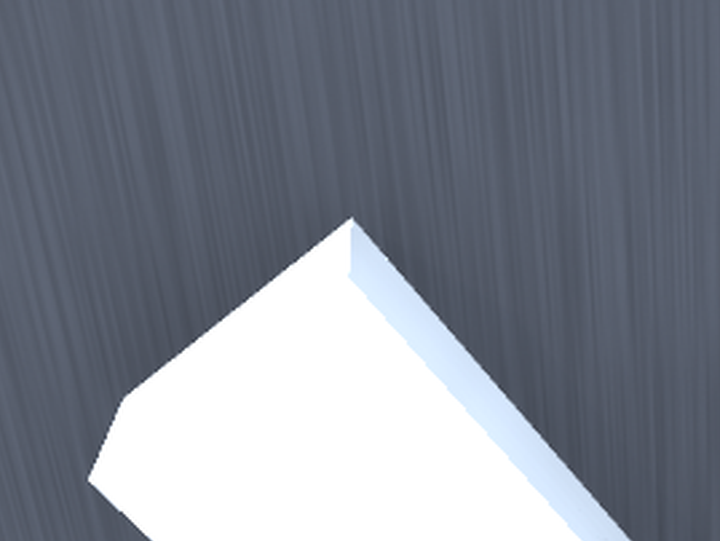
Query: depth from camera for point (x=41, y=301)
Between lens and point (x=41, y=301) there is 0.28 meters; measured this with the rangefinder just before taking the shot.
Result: 0.28 meters.
